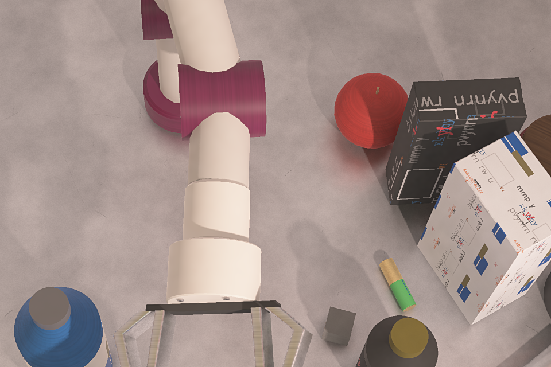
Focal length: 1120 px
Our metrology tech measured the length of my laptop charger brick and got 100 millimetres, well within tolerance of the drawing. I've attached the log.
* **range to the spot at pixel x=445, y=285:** 1046 millimetres
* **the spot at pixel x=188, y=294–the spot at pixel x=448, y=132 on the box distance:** 295 millimetres
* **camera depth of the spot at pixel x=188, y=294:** 781 millimetres
